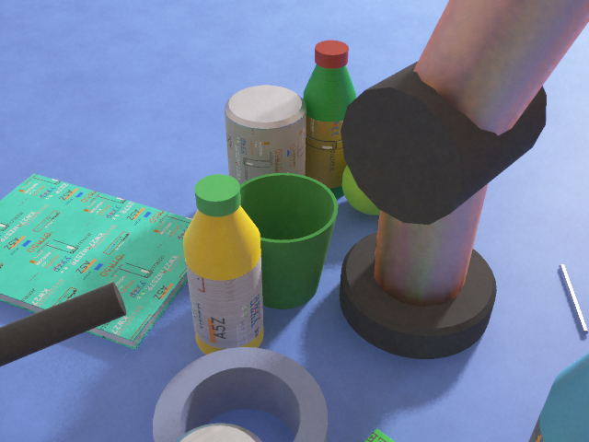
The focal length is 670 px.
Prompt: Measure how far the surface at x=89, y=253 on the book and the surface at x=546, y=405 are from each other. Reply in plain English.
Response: Somewhere around 40.7 cm.

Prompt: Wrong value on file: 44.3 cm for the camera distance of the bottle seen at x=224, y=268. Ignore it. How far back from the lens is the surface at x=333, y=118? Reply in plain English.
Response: Depth: 61.2 cm.

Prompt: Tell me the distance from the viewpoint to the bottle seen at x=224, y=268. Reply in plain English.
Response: Estimated at 45.4 cm.

